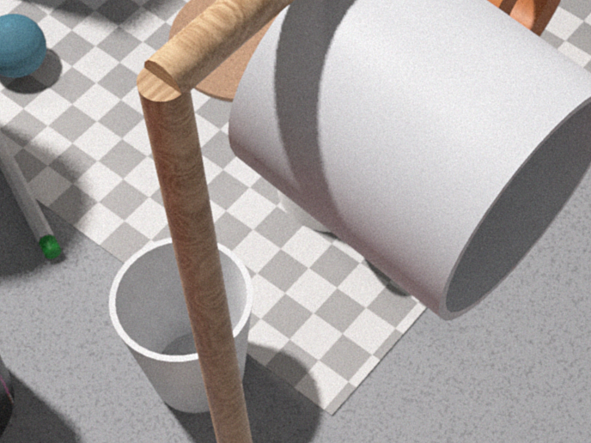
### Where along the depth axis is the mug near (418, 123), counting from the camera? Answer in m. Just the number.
0.377

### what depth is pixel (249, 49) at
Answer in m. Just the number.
0.922

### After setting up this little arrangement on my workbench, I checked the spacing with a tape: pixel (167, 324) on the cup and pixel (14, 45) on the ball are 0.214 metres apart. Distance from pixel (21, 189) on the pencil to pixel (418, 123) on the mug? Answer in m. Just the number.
0.526

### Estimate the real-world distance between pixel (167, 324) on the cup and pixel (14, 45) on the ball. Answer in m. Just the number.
0.214

